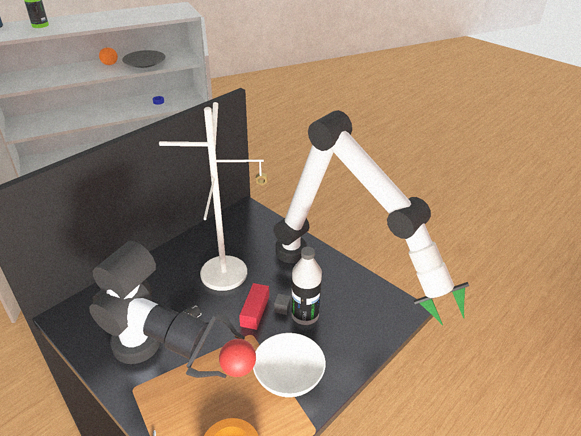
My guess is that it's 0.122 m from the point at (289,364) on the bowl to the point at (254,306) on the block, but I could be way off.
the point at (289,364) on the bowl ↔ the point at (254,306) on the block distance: 0.168 m
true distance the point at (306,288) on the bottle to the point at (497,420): 1.14 m
